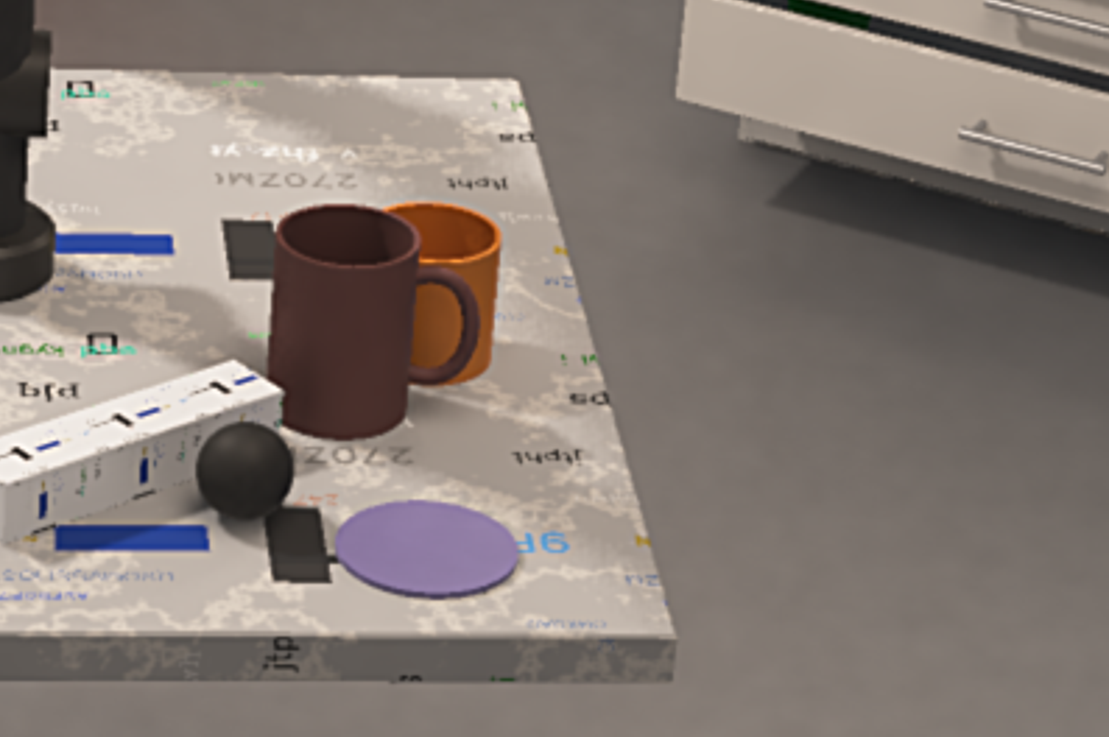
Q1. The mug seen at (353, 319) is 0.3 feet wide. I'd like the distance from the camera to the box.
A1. 6.5 feet

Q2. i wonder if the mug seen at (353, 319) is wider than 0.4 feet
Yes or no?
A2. No

